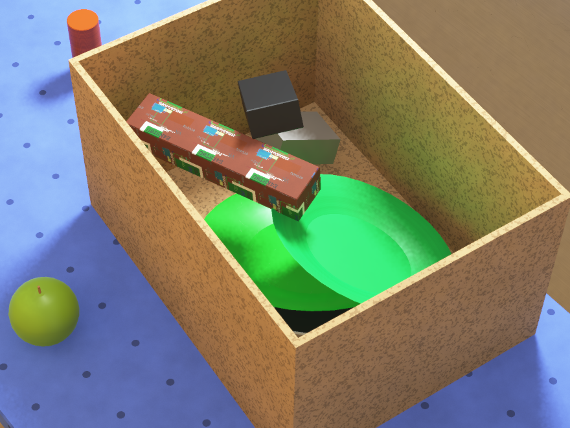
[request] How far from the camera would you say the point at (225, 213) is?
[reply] 145.5 centimetres
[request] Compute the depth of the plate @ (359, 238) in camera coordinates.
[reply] 136 centimetres
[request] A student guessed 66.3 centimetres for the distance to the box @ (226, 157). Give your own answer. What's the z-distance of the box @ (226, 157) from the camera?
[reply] 131 centimetres
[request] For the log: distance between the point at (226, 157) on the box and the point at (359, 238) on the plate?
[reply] 16.2 centimetres
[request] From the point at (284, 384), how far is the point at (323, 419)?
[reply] 7.8 centimetres
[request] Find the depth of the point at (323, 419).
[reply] 123.7 centimetres
